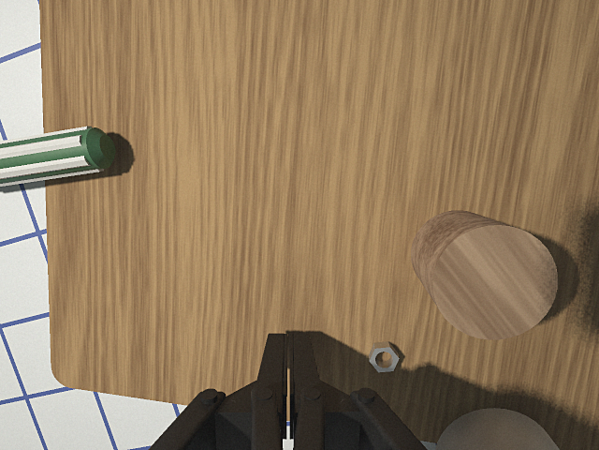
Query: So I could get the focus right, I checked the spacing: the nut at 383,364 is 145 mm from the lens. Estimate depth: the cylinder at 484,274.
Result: approximately 102 mm
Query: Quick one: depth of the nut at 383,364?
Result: 145 mm
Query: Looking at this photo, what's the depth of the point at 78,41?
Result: approximately 144 mm
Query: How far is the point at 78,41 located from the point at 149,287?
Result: approximately 99 mm
